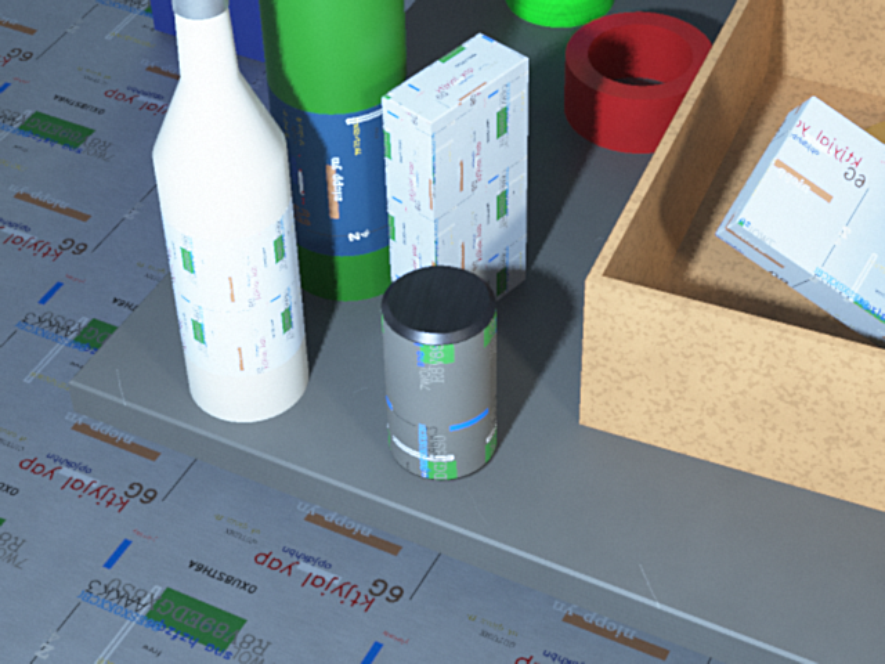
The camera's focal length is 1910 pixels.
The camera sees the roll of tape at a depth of 1430 millimetres.
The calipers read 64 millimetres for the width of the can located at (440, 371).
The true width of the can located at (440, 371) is 64 millimetres.
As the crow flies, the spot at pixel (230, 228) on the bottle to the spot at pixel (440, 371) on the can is 143 millimetres.
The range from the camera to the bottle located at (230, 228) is 1081 millimetres.
